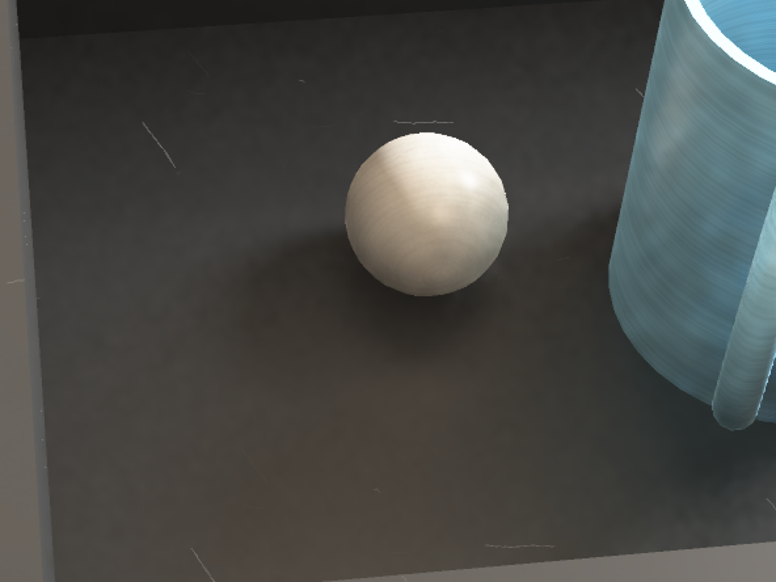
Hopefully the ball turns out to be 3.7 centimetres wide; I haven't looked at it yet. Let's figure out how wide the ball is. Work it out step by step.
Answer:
Depth ≈ 54.6 cm
Edges: (369, 156), (484, 271)
Size in pixels = sqrt((484 - 369)^2 + (271 - 156)^2) = 163 px
Focal length ≈ 2270 px
Actual size = depth * size in pixels / focal length = 54.6 * 163 / 2270 = 3.9 cm
